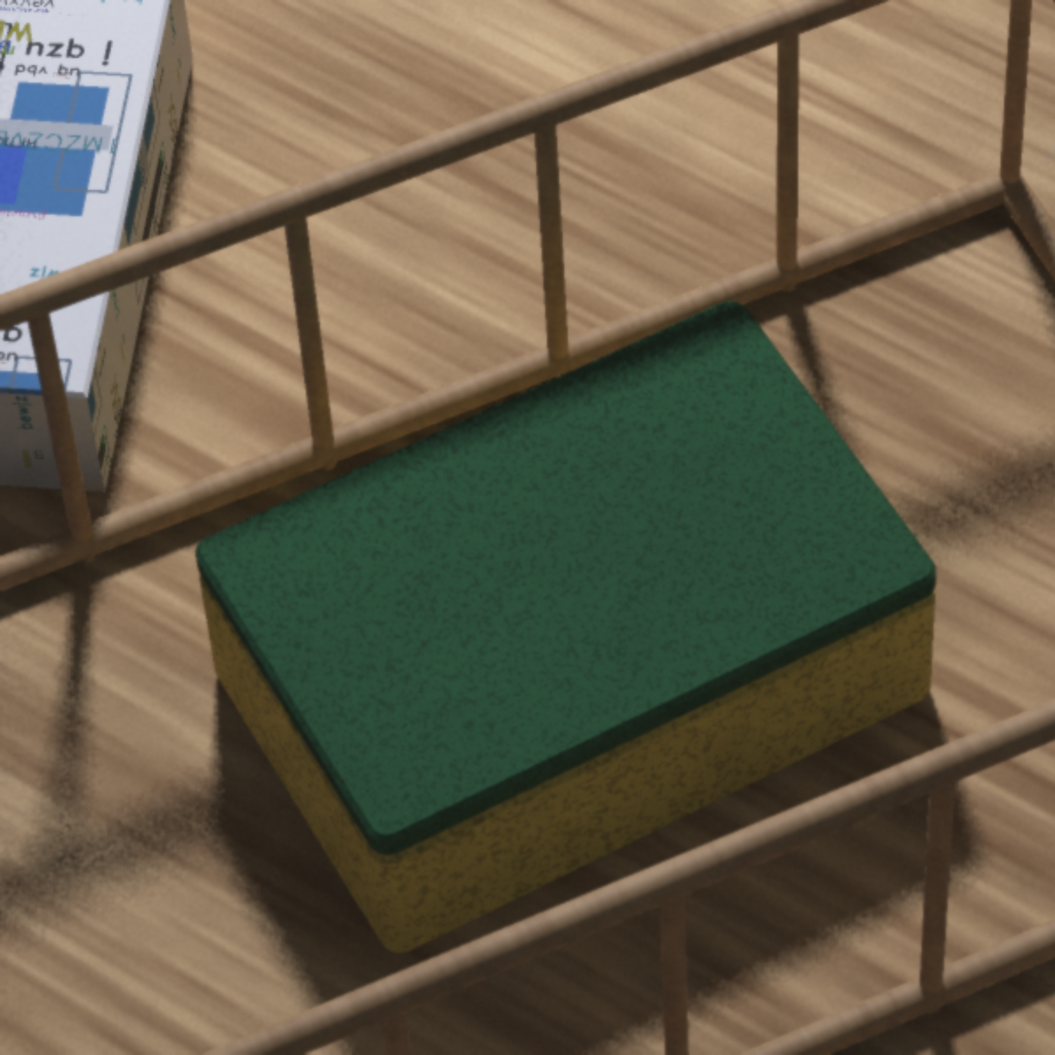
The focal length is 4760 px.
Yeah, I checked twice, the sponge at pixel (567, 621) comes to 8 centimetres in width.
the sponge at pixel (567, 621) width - 8 centimetres
